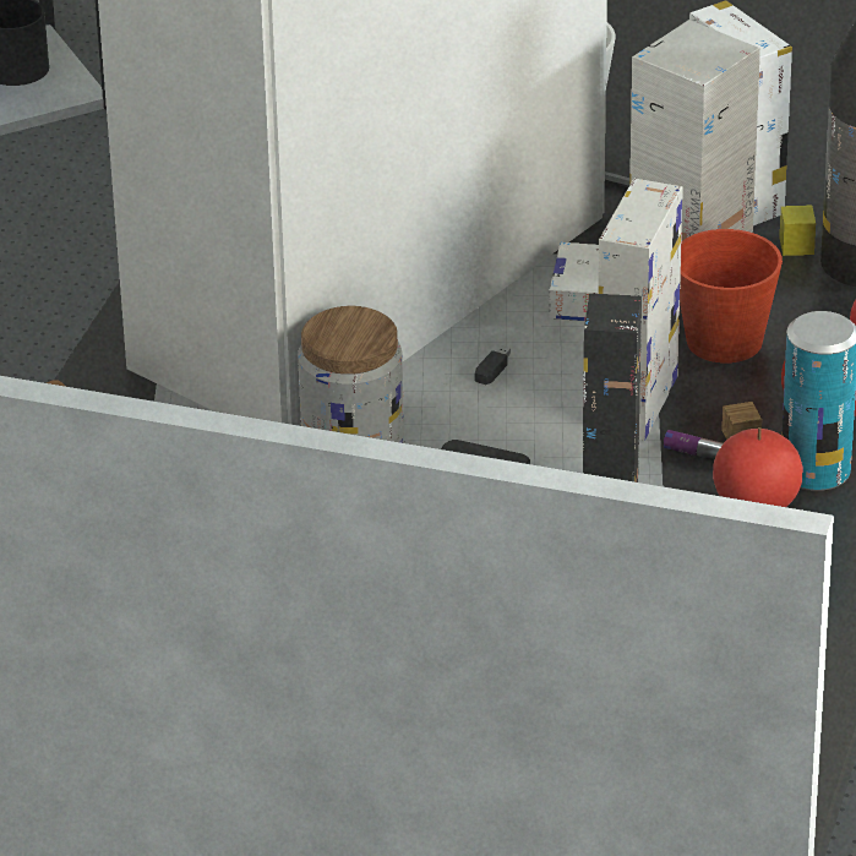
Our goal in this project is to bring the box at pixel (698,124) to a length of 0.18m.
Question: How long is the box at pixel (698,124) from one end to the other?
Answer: 0.17m

